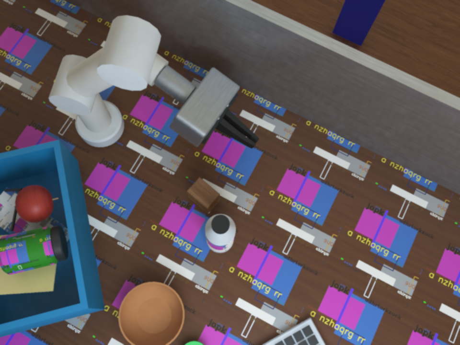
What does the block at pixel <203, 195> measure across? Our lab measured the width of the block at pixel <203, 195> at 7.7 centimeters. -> 7.7 centimeters.
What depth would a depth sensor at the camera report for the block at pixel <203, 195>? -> Around 117.7 centimeters.
